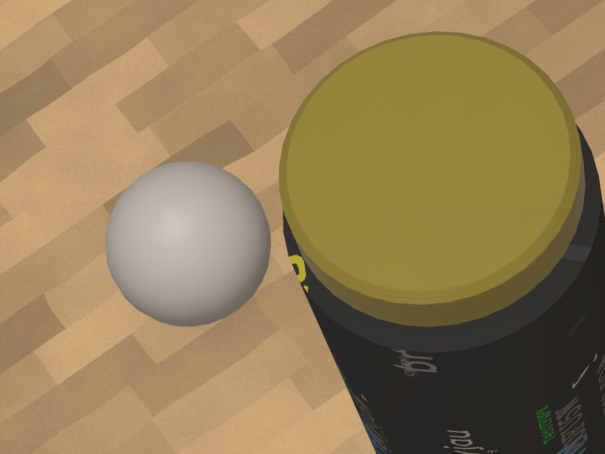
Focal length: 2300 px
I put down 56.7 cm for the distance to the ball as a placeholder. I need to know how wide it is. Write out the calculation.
Distance ≈ 58.8 cm
Edge pixels: (118, 287), (257, 199)
Apparent size = sqrt((257 - 118)^2 + (287 - 199)^2) = 165 px
Physical size = distance * apparent size / focal length = 58.8 * 165 / 2300 = 4.2 cm
